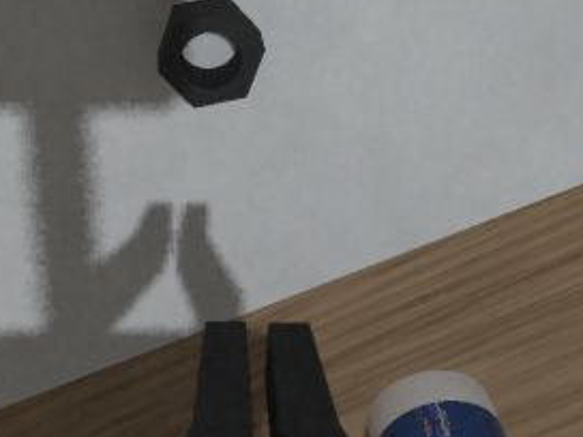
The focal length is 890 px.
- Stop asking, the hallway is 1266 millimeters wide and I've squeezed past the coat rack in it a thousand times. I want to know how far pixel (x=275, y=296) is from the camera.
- 304 millimeters.
